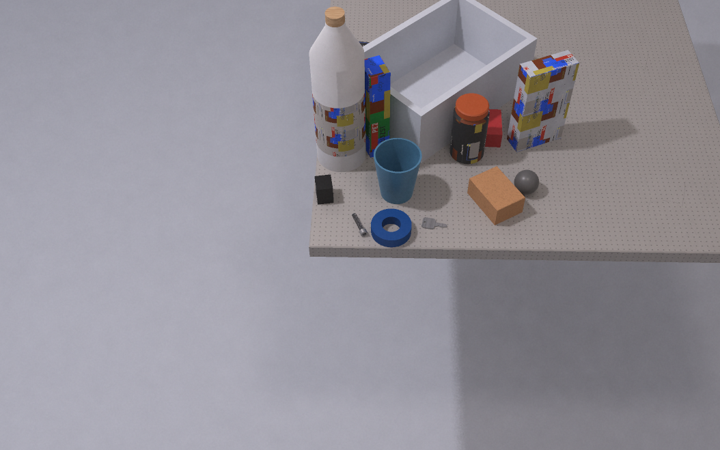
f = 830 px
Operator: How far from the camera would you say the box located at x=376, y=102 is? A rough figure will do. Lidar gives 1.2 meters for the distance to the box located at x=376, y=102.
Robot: 1.2 meters.
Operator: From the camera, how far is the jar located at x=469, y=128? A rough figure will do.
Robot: 1.2 meters.
